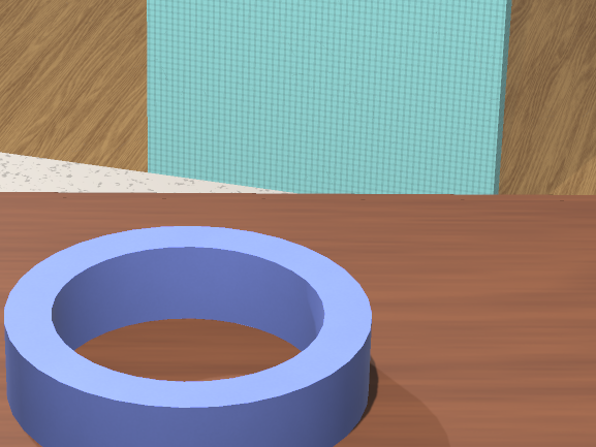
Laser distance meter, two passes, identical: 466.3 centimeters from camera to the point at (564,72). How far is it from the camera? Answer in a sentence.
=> The depth is 466.3 centimeters.
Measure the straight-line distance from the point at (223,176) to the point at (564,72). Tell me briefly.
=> 81.7 centimeters
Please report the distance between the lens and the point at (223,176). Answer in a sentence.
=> The depth is 414.3 centimeters.
